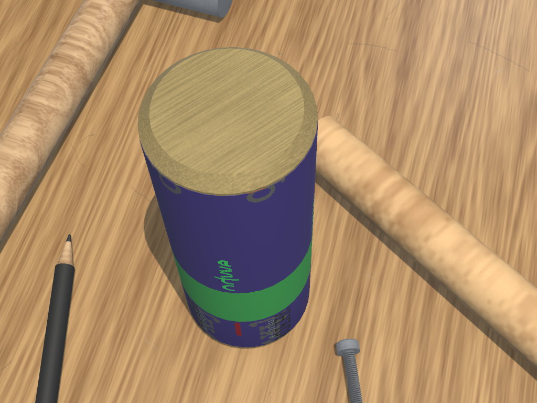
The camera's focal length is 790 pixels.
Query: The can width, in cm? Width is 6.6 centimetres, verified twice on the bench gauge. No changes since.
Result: 6.6
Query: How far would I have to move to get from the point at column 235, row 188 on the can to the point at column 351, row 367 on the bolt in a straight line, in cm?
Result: 16.7
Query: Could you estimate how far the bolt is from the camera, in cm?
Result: 40.8
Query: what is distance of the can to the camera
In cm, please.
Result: 27.9
